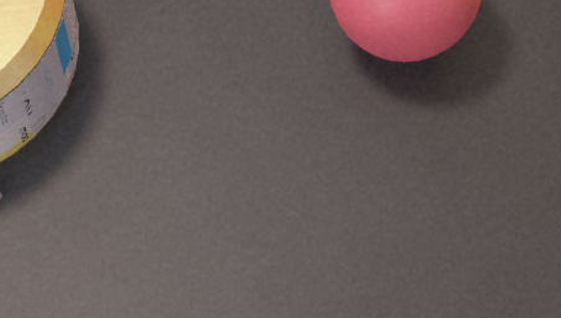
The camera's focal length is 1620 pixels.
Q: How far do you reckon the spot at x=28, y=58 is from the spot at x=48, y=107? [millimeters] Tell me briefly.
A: Approximately 23 millimeters.
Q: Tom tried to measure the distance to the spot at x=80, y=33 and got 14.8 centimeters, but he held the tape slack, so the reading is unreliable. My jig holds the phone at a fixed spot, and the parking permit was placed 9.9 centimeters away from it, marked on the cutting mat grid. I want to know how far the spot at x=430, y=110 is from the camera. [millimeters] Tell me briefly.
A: Roughly 429 millimeters from the viewpoint.
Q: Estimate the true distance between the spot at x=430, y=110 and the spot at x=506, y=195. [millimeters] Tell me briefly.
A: About 31 millimeters apart.
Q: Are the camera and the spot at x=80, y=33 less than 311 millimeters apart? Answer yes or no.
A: No.
